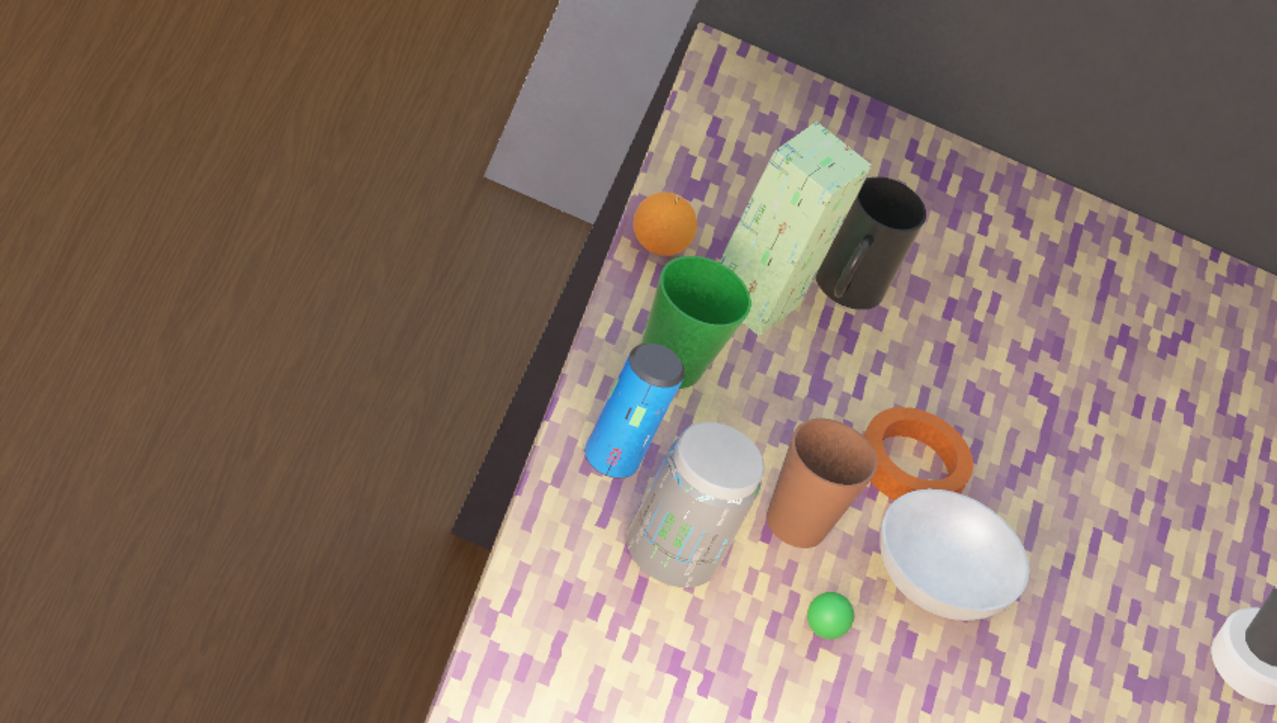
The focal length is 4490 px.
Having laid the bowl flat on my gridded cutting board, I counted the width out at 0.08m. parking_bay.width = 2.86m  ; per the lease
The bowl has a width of 0.08m.
